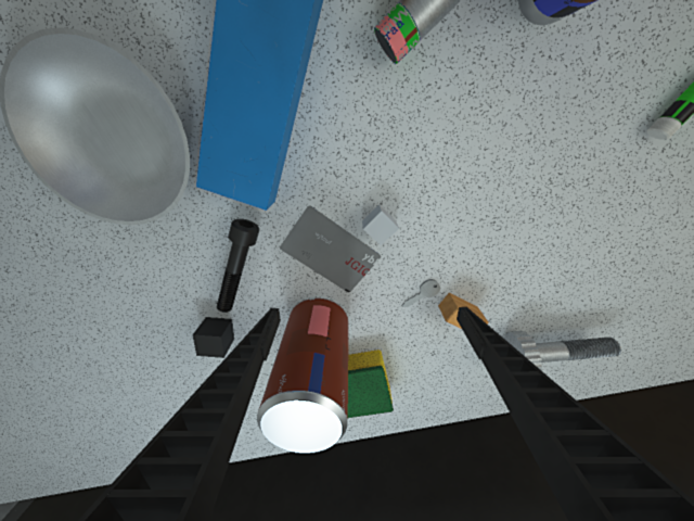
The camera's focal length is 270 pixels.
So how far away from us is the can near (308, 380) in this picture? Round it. 8 inches
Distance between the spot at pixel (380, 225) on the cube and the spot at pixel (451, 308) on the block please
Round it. 4 inches
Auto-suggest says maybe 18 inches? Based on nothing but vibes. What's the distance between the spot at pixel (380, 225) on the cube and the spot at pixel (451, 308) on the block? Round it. 4 inches
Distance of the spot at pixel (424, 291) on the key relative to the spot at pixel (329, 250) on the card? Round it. 4 inches
